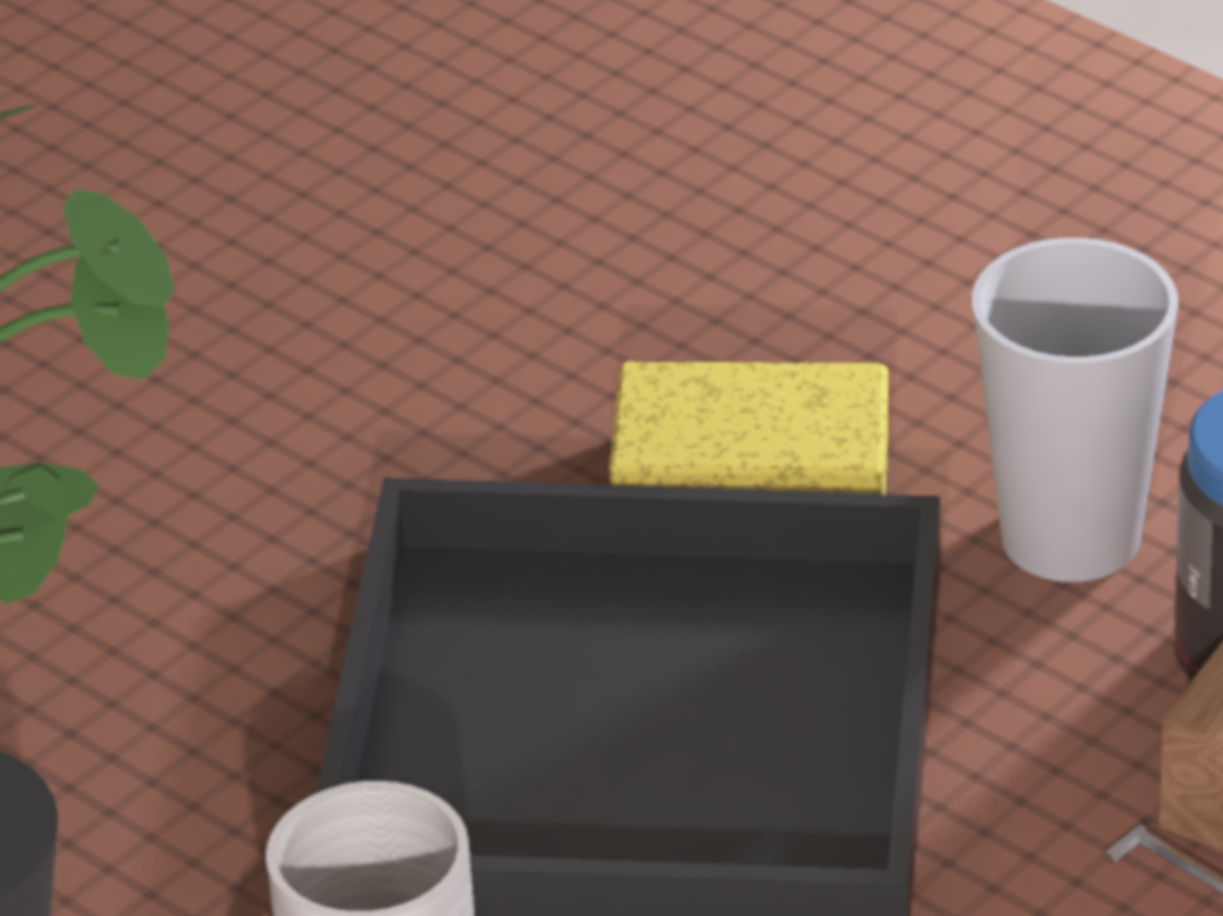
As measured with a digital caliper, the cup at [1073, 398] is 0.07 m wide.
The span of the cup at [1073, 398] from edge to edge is 0.07 m.
